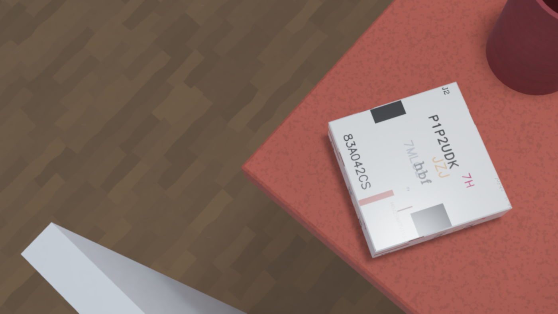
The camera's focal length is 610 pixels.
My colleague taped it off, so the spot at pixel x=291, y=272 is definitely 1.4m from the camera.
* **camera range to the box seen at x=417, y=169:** 0.524m
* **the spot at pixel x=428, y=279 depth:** 0.53m
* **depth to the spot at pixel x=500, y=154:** 0.559m
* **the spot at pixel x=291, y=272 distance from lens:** 1.4m
